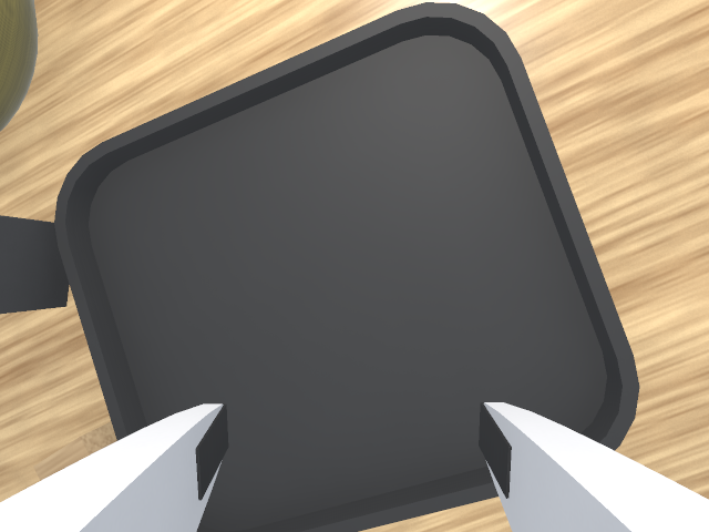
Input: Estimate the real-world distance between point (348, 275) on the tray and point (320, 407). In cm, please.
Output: Approx. 6.9 centimeters.
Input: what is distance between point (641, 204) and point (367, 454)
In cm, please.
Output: Approx. 17.8 centimeters.
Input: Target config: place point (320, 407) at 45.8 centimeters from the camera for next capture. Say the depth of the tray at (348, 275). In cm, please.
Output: Approx. 21.9 centimeters.
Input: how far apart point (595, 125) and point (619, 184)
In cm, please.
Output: Approx. 3 centimeters.
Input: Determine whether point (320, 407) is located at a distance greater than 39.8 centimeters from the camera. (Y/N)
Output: N.
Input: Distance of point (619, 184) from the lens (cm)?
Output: Approx. 20.1 centimeters.
